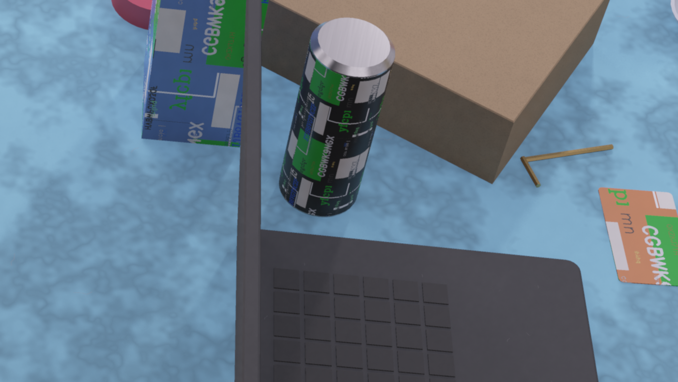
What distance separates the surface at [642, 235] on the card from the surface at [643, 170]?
about 65mm
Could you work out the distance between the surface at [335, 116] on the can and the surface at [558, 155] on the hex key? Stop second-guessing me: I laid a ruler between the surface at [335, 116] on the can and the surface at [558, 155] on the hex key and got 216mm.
216mm
